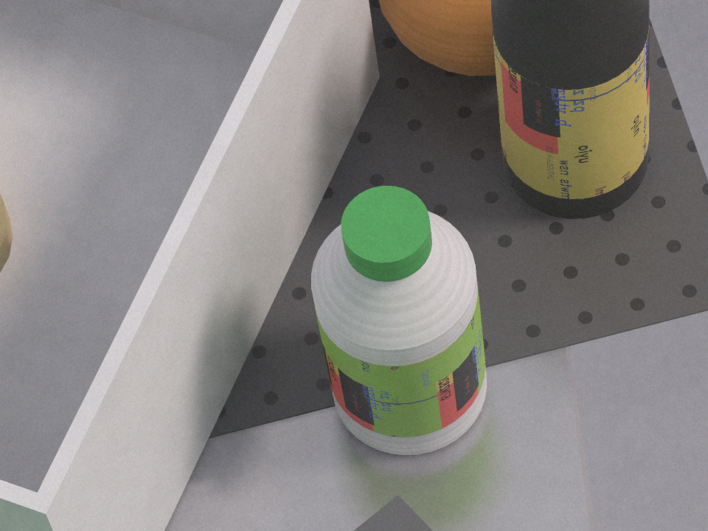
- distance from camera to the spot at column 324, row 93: 107.9 centimetres
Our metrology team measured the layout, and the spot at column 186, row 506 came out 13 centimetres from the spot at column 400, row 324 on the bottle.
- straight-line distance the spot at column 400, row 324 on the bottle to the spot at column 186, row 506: 13 centimetres
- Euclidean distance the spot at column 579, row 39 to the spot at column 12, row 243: 25.3 centimetres
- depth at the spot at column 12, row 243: 113.9 centimetres
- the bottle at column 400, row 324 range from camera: 100.5 centimetres
